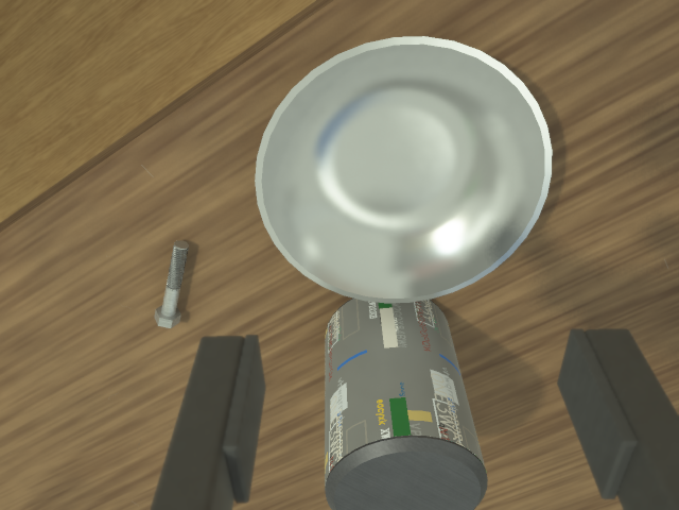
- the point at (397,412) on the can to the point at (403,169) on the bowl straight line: 4.6 inches.
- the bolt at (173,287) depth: 12.7 inches.
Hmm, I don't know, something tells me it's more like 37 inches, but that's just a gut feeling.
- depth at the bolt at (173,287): 12.7 inches.
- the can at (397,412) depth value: 10.2 inches.
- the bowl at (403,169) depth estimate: 11.4 inches.
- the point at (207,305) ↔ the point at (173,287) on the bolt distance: 1.1 inches.
